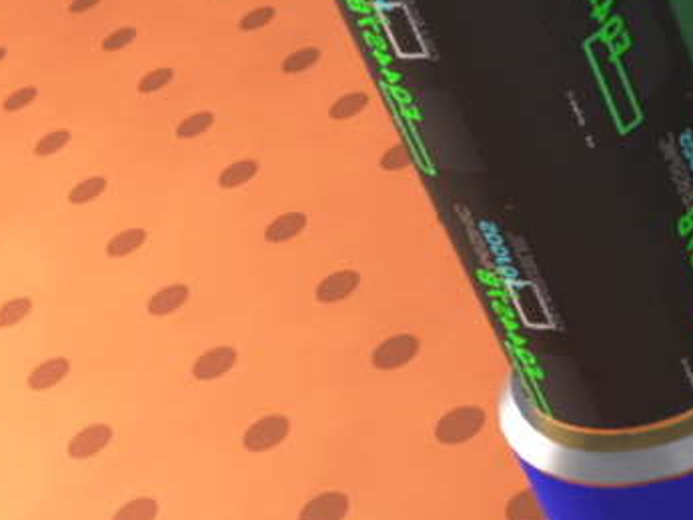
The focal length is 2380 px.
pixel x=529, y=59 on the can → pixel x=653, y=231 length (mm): 43
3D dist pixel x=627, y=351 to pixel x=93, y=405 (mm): 554
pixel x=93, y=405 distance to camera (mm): 958
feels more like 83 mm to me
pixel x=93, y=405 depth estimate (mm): 958
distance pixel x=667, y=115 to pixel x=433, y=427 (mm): 463
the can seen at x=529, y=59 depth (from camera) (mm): 390
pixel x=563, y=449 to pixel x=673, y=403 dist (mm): 26
